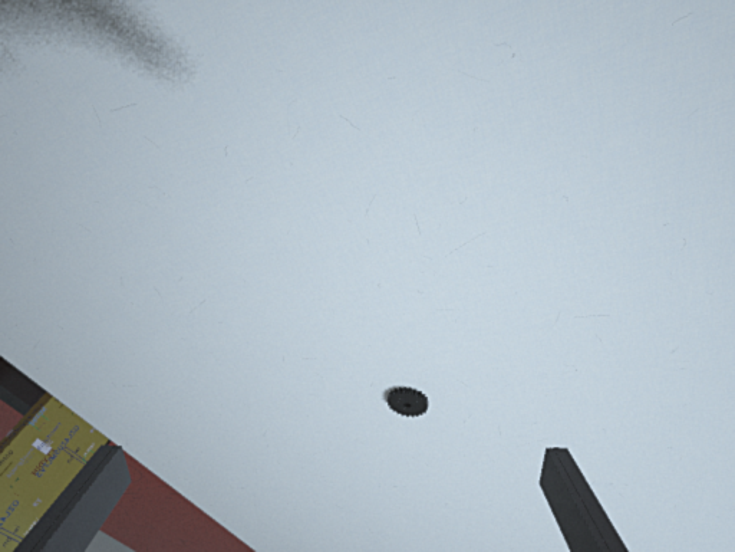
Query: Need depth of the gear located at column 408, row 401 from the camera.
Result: 51.2 centimeters
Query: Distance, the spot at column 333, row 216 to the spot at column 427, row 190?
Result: 8.8 centimeters
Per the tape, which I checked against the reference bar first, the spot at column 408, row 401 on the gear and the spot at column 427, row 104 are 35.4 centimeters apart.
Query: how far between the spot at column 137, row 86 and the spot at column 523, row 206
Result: 32.7 centimeters
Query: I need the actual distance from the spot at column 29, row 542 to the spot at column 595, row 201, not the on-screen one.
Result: 35.9 centimeters
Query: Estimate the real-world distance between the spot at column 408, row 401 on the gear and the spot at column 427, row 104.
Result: 35.4 centimeters
